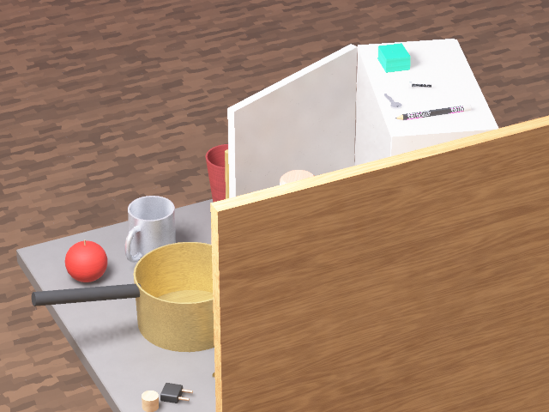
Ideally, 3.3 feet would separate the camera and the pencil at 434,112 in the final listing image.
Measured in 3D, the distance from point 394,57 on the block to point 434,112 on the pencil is 0.5 feet.
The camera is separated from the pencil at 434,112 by 9.5 feet.
